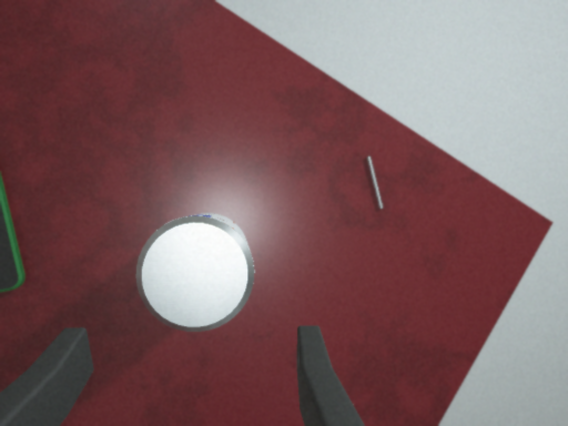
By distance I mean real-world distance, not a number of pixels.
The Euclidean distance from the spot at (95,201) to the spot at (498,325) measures 1293mm.
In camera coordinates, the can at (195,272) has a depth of 238mm.
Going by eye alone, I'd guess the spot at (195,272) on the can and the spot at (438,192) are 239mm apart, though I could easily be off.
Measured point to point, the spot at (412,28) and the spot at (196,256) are 1239mm apart.
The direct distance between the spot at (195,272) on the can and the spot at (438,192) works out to 242mm.
